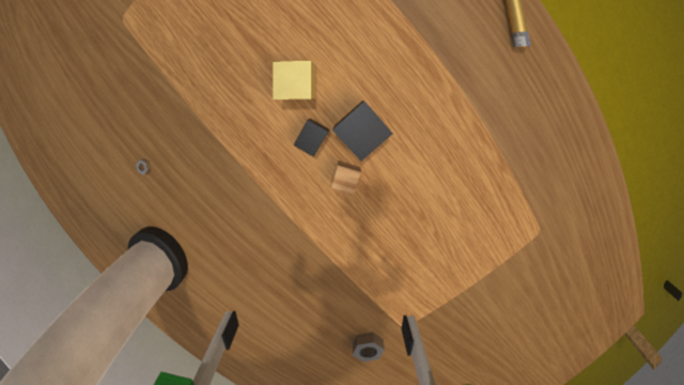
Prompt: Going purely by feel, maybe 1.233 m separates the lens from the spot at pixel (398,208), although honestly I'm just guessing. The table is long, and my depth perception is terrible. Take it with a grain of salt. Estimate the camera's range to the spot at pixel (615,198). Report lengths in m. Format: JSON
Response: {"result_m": 0.297}

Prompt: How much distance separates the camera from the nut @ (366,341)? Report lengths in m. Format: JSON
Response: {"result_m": 0.355}

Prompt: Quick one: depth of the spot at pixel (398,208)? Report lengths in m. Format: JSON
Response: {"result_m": 0.306}

